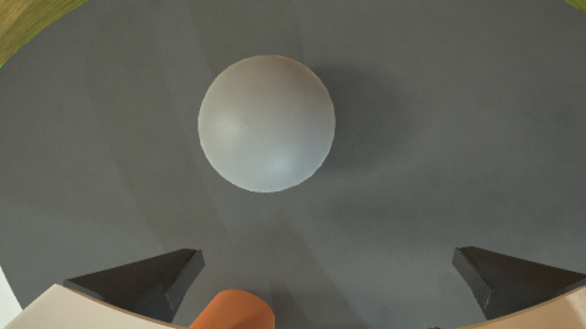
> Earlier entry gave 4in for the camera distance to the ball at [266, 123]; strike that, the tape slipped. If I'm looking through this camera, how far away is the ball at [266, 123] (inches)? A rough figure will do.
3in
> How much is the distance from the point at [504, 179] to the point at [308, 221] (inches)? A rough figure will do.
5in
